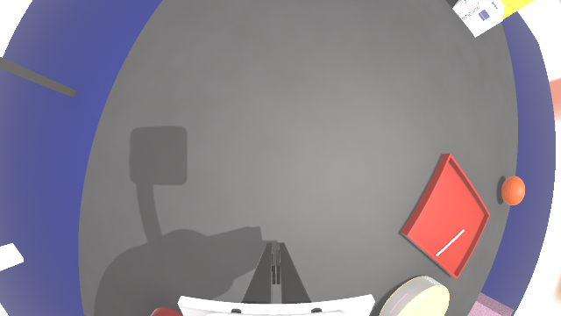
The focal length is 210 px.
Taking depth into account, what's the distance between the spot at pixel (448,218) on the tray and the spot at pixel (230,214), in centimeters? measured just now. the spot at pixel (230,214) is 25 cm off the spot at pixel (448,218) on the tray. 25 cm.
